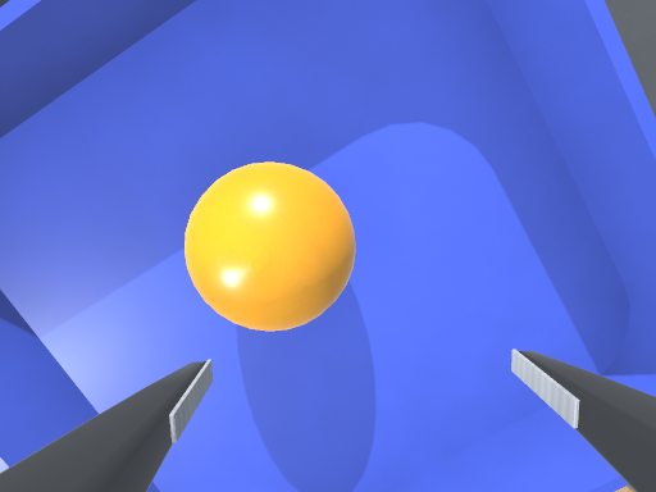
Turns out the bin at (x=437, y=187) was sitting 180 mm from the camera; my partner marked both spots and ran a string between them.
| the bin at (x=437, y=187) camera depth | 180 mm |
